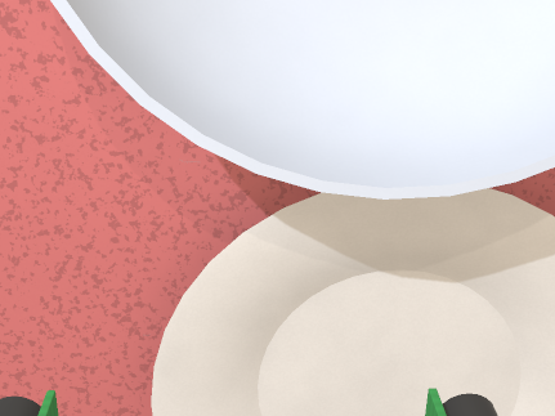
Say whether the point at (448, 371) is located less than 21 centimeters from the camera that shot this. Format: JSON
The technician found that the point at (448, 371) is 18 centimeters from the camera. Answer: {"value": true}
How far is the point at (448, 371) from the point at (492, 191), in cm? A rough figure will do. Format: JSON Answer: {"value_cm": 5}
